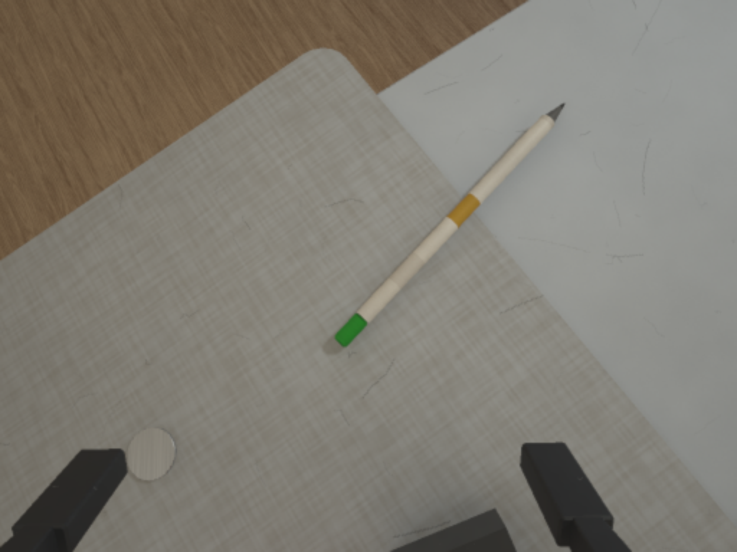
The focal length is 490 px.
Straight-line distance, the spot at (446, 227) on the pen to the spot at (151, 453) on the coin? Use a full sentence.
As the crow flies, the spot at (446, 227) on the pen to the spot at (151, 453) on the coin is 15.8 centimeters.

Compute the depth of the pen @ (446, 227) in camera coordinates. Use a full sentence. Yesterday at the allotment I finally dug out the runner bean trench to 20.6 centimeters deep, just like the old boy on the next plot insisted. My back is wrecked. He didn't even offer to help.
Measured from the camera, the pen @ (446, 227) is 21 centimeters away.

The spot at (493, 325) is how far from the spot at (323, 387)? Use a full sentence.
A string stretched from the spot at (323, 387) to the spot at (493, 325) would measure 7.6 centimeters.

